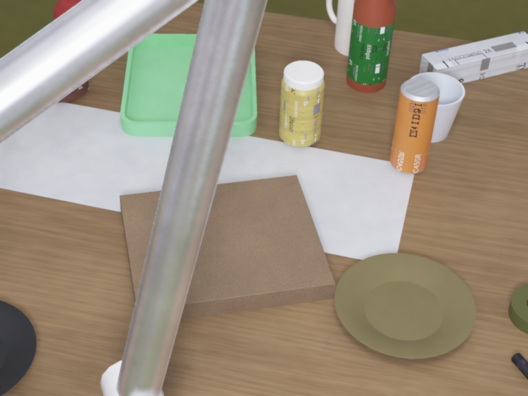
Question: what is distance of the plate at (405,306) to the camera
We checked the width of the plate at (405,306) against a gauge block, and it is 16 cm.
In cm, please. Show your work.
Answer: True size ≈ 16.0 cm (your figure)
Opposite edges: (335, 305), (475, 305)
Apparent size = 475 - 335 = 140 px
Focal length ≈ 990 px
Distance from the camera = focal length * true size / apparent size = 990 * 16.0 / 140 = 113.1 cm
